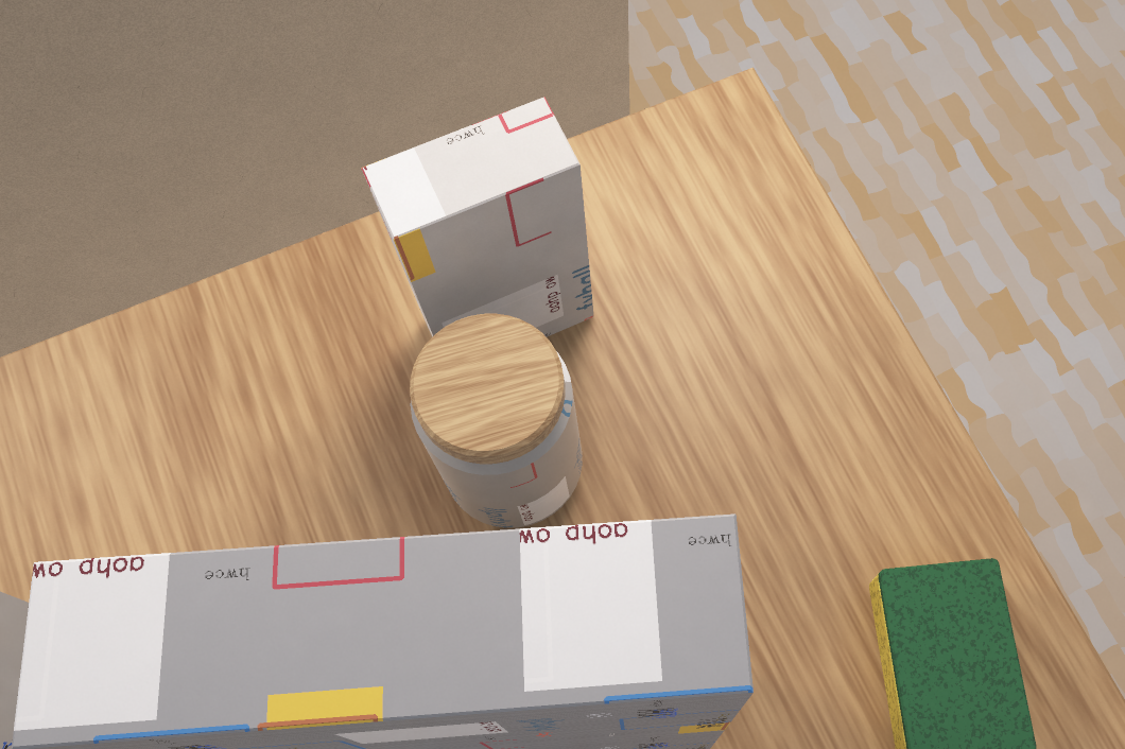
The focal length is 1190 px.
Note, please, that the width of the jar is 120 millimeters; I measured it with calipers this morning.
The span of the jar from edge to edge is 120 millimeters.
